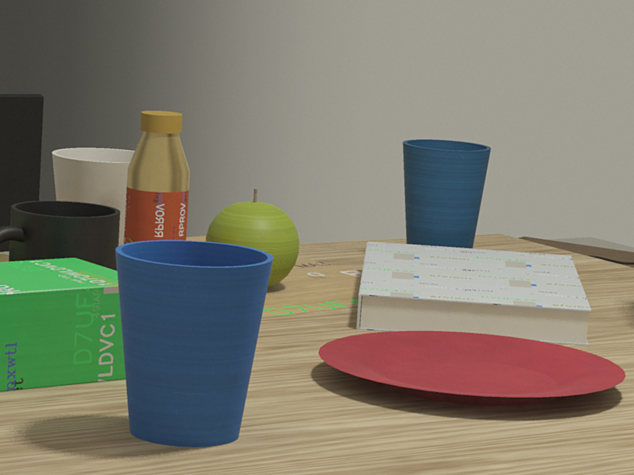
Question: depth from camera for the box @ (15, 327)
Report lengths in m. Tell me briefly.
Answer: The scene depth at the box @ (15, 327) is 1.43 meters.

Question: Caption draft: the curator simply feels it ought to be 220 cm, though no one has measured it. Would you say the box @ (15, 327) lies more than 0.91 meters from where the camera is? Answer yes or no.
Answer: yes

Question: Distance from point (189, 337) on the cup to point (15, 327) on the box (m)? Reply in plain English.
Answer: Straight-line distance, point (15, 327) on the box to point (189, 337) on the cup: 0.16 meters.

